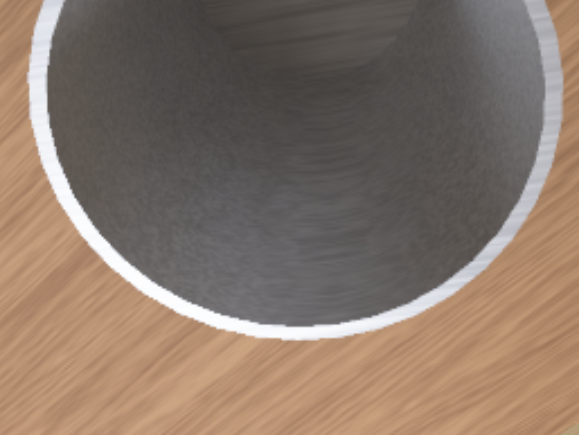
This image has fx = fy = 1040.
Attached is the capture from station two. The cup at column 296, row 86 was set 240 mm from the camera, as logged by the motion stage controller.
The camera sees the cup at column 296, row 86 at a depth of 240 mm.
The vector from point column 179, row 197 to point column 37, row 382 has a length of 125 mm.
